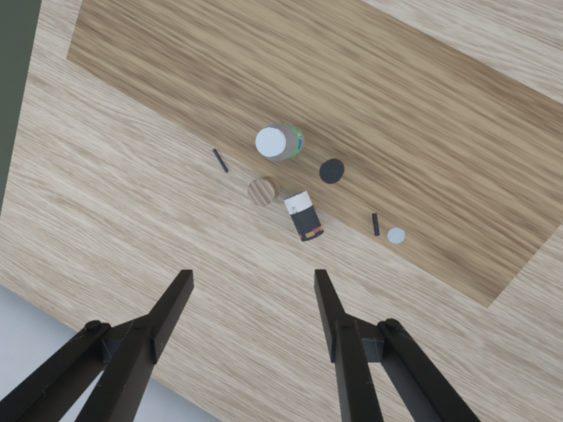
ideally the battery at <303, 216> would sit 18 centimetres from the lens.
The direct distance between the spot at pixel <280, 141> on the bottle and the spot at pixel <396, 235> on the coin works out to 20.4 centimetres.
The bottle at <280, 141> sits 34 centimetres from the camera.
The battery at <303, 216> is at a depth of 41.9 centimetres.
